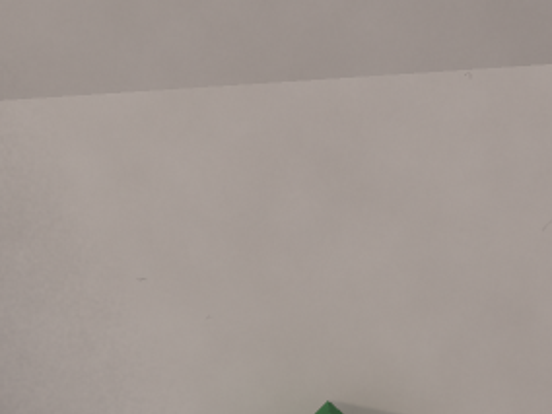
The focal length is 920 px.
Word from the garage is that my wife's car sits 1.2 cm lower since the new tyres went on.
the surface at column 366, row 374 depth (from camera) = 27 cm
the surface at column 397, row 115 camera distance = 26 cm
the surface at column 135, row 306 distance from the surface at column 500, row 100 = 12 cm
